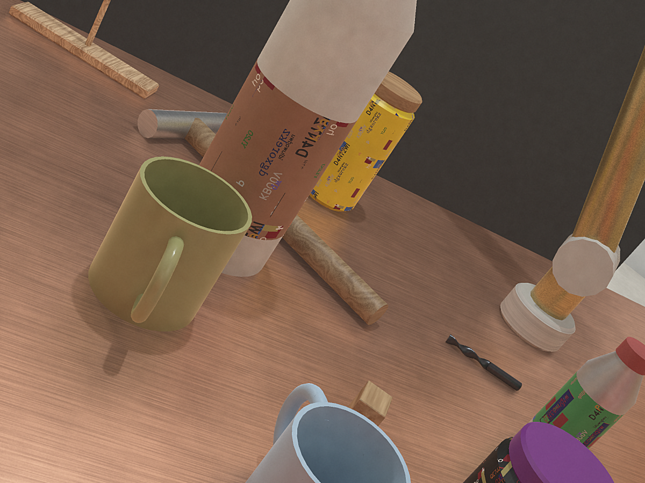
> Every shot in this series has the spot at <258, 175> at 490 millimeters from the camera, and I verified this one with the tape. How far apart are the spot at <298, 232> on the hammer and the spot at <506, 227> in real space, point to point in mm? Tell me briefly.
Straight line: 627 millimeters.
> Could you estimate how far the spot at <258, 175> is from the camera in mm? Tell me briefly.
Depth: 490 millimeters.
